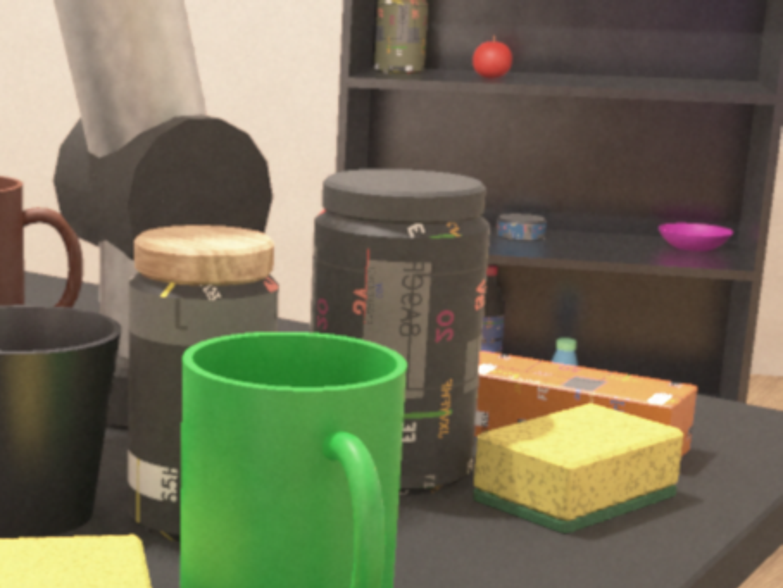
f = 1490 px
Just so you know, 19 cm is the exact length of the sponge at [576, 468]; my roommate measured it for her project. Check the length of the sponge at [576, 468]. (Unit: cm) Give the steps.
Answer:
Physical size ~ 19.0 cm (as stated)
So the length is 19.0 cm.
